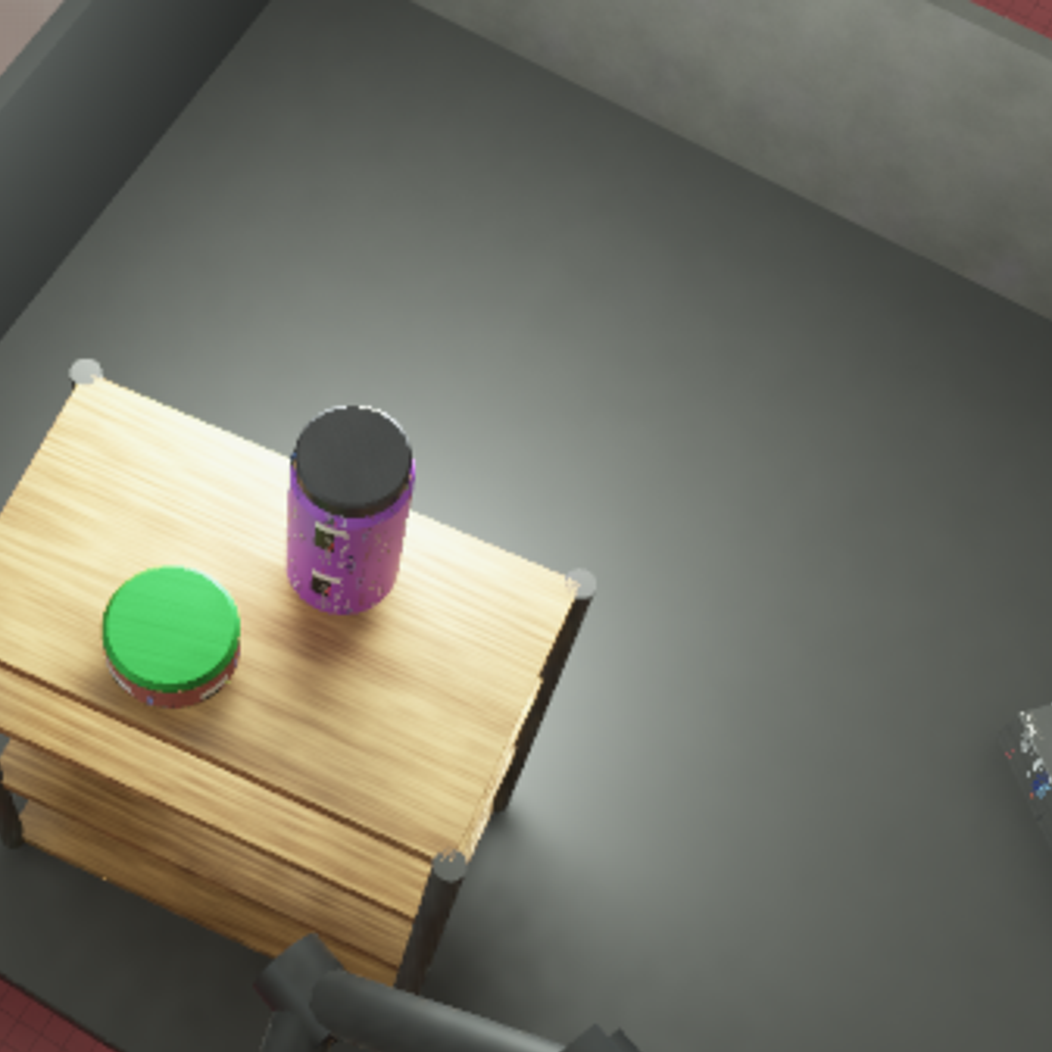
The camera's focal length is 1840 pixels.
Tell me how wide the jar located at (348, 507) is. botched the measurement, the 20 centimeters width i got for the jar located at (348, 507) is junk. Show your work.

Depth: about 105.1 cm
Edges: (287, 507), (408, 512)
Span in the image = sqrt((408 - 287)^2 + (512 - 507)^2) = 121 px
Physical span = depth * span in the image / focal length = 105.1 * 121 / 1840 = 6.9 cm
